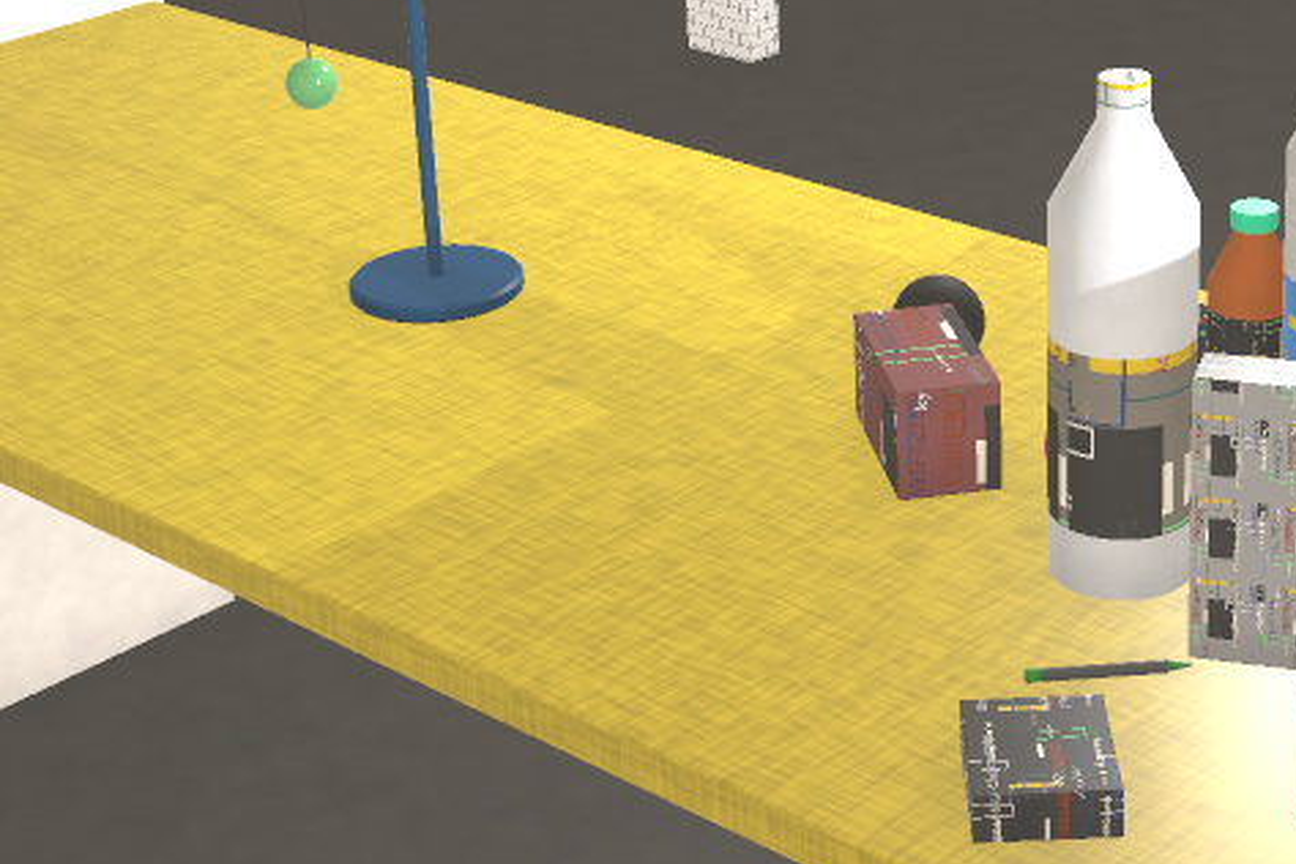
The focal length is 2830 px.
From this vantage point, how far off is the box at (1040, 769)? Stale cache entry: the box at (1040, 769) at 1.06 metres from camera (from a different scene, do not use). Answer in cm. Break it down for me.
Real span: about 7.8 cm
Edge pixels: (964, 771), (1117, 765)
Apparent span = sqrt((1117 - 964)^2 + (771 - 765)^2) = 153 px
Depth = focal length * real span / apparent span = 2830 * 7.8 / 153 = 144.3 cm
